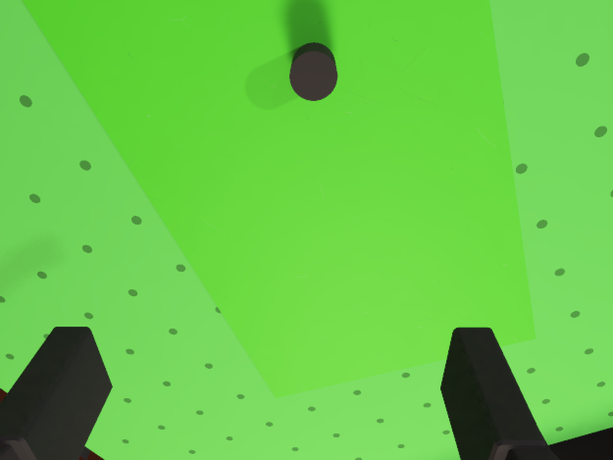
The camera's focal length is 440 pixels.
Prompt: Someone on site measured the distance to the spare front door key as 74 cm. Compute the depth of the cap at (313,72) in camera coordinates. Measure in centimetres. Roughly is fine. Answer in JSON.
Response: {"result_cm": 22}

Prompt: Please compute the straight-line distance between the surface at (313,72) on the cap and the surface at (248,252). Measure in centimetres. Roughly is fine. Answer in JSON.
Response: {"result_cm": 14}

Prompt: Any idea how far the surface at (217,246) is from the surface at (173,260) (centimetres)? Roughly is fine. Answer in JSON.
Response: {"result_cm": 4}

